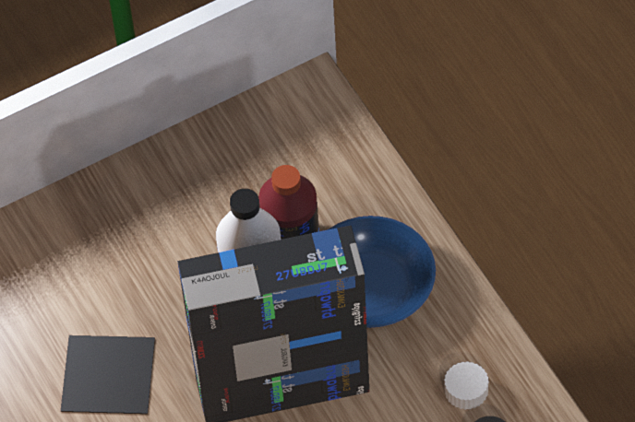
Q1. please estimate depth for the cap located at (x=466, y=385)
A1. about 9.4 feet

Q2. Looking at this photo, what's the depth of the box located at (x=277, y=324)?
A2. about 9 feet

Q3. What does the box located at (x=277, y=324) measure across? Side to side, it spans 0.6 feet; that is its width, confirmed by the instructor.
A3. 0.6 feet

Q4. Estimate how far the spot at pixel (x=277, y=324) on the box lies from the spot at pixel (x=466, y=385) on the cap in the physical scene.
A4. about 0.8 feet

